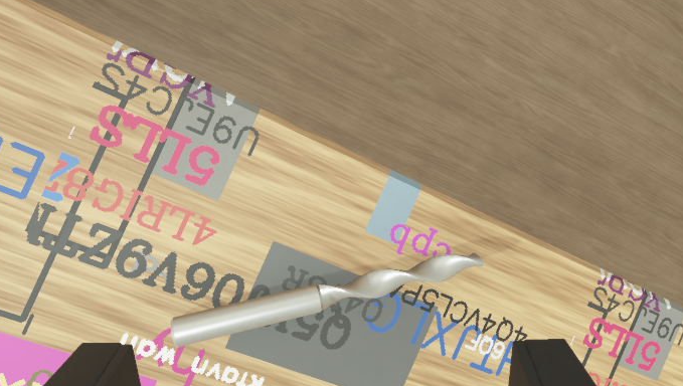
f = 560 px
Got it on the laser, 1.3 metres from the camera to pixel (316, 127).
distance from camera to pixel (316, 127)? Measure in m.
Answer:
1.3
